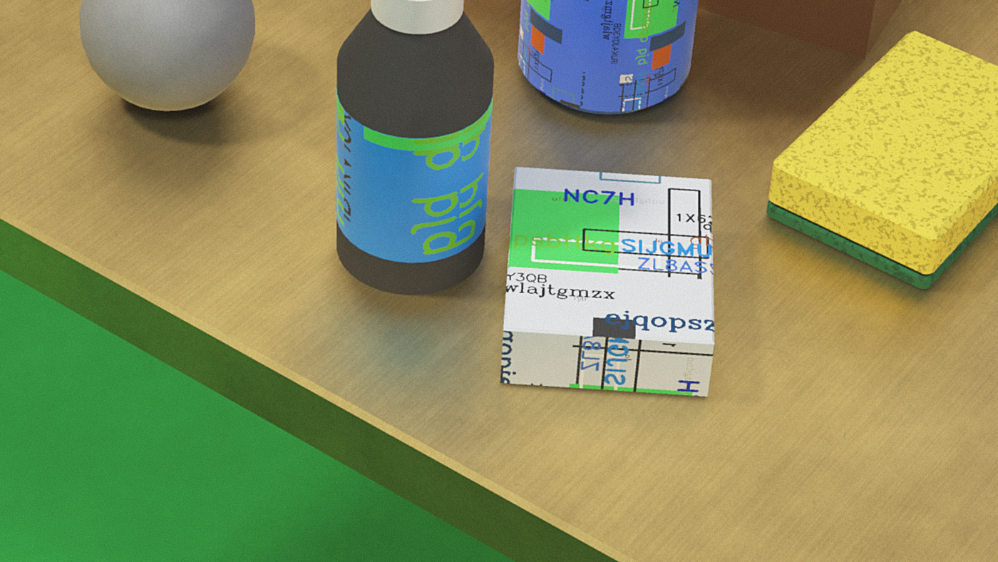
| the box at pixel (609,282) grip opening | 6.9 cm |
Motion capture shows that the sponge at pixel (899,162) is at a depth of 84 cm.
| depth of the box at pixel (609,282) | 79.1 cm |
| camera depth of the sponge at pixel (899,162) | 84 cm |
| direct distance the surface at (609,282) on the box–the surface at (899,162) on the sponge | 11.5 cm |
